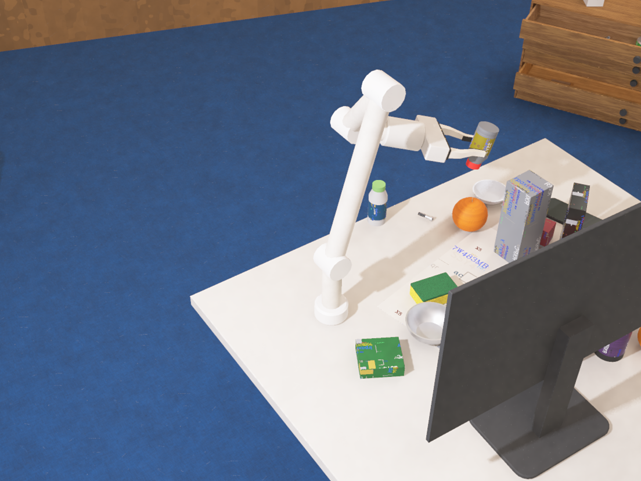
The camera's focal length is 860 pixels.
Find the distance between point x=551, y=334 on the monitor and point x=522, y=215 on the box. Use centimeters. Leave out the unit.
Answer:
47
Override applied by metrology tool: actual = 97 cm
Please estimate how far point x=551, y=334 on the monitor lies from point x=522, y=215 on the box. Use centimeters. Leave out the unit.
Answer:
97
